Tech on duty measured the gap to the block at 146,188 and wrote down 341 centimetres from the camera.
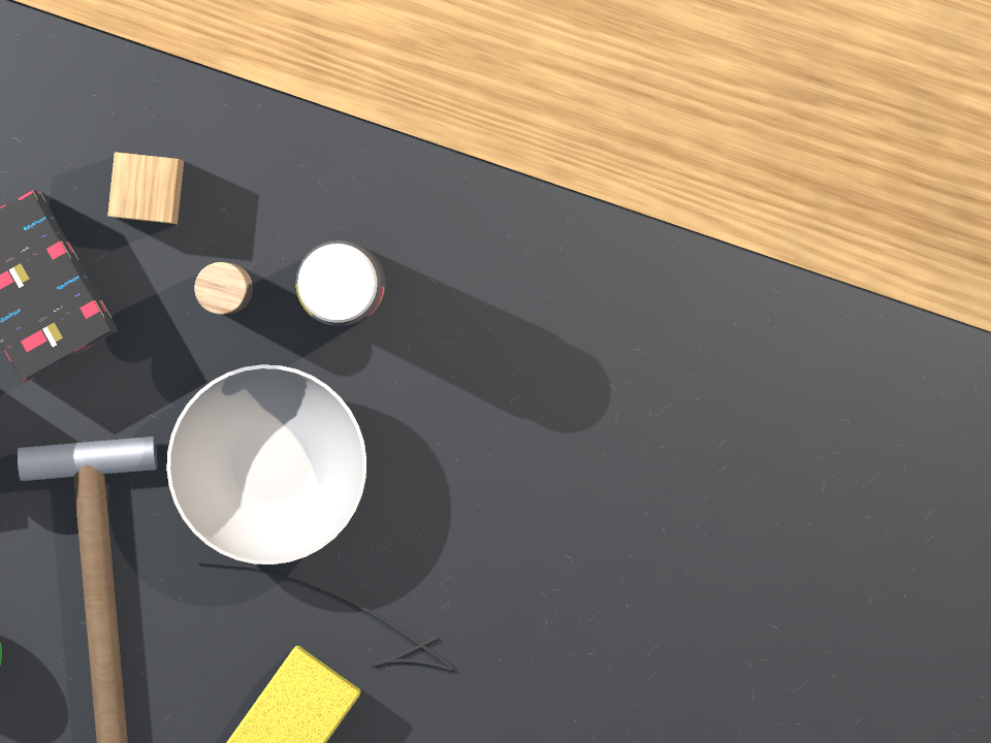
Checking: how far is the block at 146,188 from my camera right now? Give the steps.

Distance from the camera = 341.0 cm (from the question)
There's nothing to calculate: the depth is 341.0 cm.
